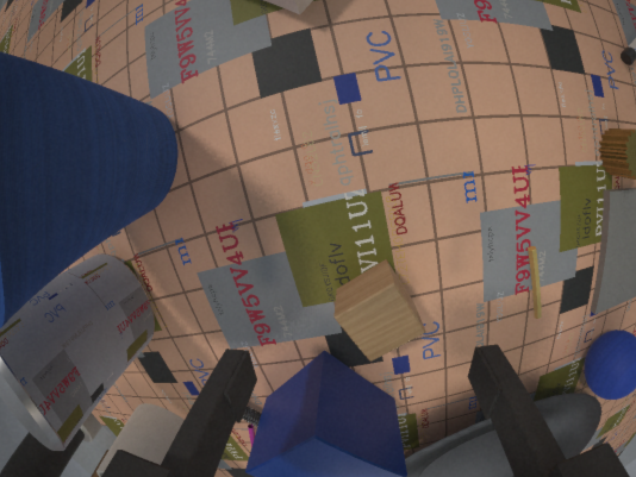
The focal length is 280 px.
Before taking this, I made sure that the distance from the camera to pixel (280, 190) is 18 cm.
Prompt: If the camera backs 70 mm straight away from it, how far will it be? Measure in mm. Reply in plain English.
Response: It works out to 250 mm.

